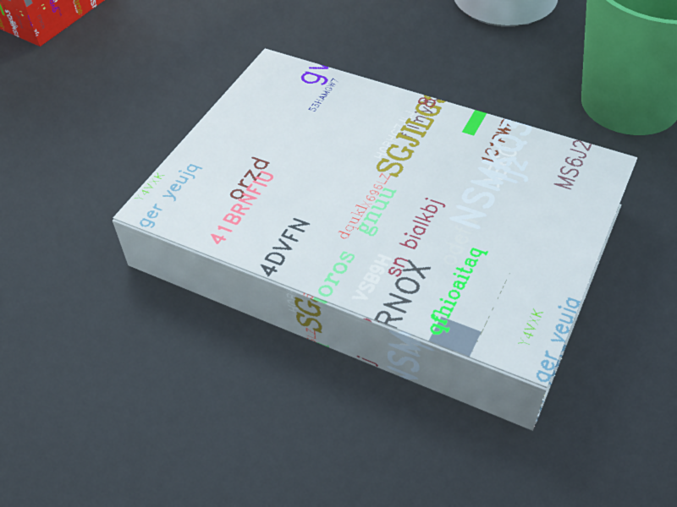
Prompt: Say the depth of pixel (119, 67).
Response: Close to 522 mm.

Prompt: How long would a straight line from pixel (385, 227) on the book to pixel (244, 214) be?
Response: roughly 66 mm

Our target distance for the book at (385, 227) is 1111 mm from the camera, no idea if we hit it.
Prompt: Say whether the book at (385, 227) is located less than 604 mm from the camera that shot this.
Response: yes

